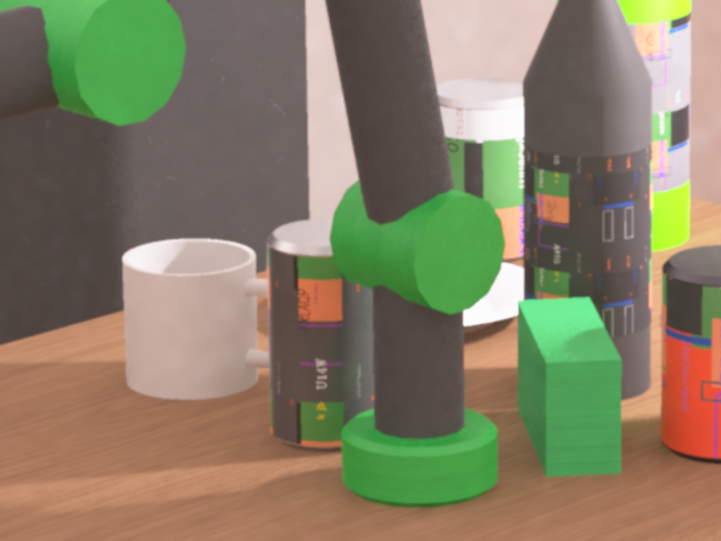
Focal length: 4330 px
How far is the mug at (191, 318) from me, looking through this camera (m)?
2.56 meters
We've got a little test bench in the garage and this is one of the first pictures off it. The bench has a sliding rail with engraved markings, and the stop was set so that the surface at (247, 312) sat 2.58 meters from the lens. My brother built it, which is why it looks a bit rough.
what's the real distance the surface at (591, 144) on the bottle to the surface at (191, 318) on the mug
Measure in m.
0.26 meters
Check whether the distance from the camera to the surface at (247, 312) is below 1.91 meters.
no
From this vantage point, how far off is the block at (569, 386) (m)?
2.41 meters
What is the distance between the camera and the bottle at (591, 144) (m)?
2.51 meters
